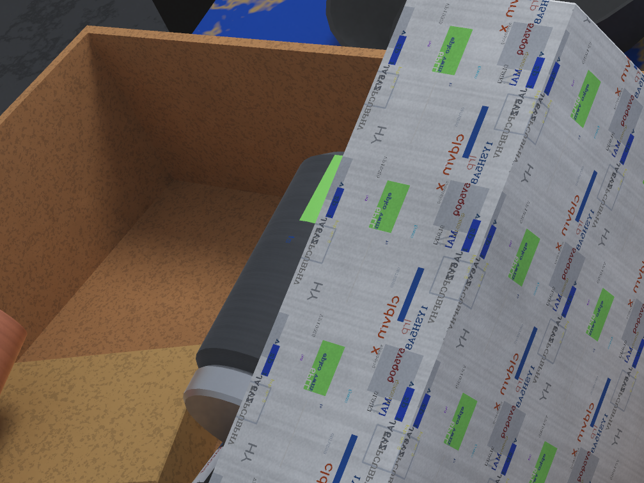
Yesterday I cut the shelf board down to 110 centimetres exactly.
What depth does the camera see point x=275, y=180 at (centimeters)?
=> 102.6 centimetres
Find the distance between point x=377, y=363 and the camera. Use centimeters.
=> 51.8 centimetres
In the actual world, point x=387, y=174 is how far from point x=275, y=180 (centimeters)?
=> 48.6 centimetres
